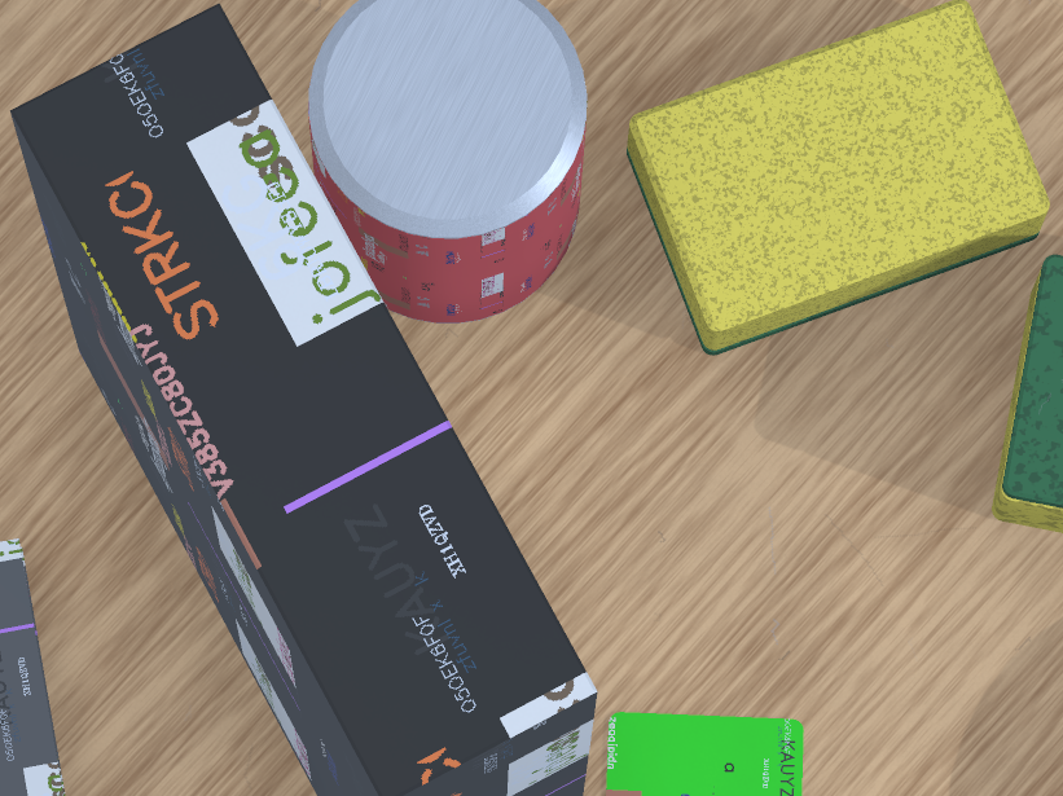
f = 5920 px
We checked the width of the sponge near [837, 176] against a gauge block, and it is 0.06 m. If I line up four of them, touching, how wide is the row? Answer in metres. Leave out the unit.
0.24
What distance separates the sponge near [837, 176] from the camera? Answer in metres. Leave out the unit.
1.4
